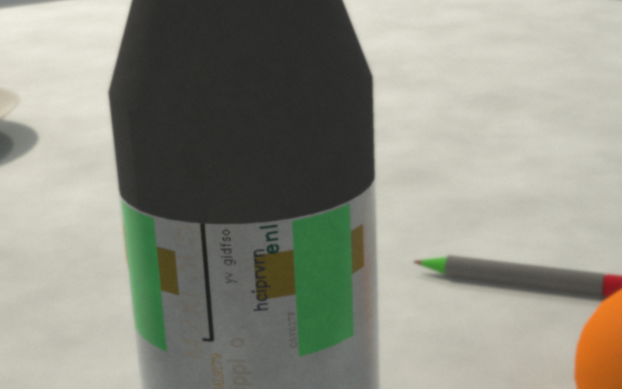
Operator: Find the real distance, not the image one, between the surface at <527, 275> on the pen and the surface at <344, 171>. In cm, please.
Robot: approx. 23.6 centimeters
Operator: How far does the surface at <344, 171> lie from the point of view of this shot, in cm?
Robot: approx. 22.7 centimeters
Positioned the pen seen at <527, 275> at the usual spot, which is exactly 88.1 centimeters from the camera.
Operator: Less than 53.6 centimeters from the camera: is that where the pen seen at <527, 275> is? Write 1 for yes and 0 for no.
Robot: 0
